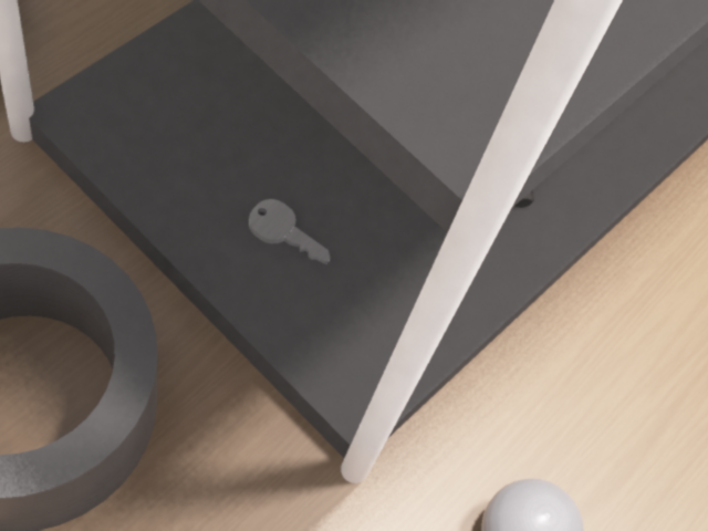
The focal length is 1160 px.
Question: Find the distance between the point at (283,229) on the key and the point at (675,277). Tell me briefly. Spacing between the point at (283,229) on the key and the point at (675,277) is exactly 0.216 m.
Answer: 0.216 m

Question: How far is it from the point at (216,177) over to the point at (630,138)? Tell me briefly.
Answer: Straight line: 0.23 m.

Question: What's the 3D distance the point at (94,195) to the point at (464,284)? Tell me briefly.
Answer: Straight line: 0.28 m.

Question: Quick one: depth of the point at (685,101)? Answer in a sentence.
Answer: The depth is 0.66 m.

